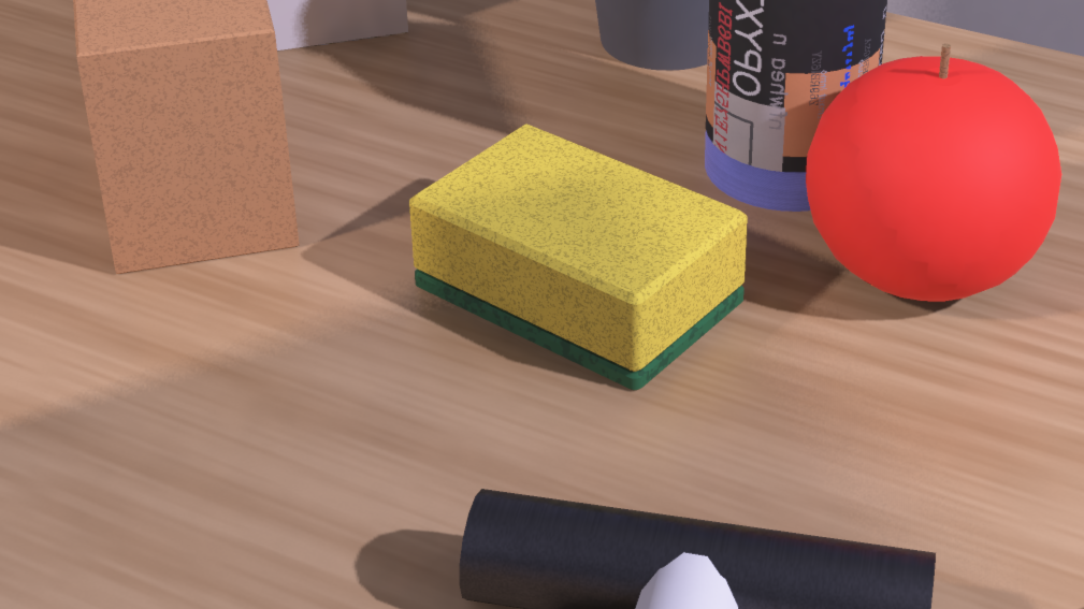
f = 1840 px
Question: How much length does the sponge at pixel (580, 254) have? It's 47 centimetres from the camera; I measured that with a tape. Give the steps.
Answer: Depth = 47.0 cm (as stated)
Edge pixels: (420, 192), (725, 316)
Size in pixels = √((725 − 420)² + (316 − 192)²) = 329 px
Actual size = depth × size in pixels ÷ focal length = 47.0 × 329 ÷ 1840 = 8.4 cm
